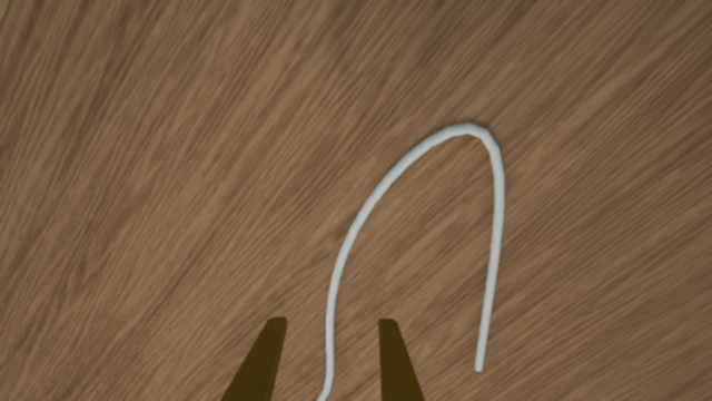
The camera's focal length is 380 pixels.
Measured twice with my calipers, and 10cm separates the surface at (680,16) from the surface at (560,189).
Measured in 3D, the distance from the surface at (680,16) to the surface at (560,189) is 10cm.
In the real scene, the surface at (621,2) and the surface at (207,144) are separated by 22.6cm, point to point.
